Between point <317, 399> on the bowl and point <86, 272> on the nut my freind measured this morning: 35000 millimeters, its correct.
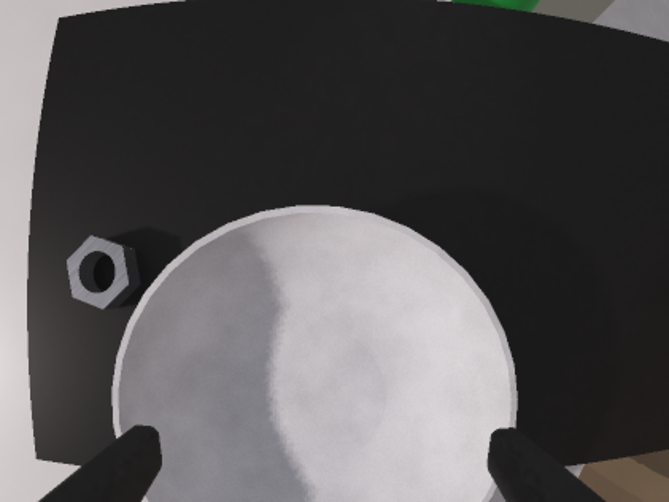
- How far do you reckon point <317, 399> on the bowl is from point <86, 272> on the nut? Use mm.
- 35000 millimeters can't be right. It looks like about 133 millimeters.
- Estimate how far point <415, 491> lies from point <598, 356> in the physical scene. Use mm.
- 124 millimeters
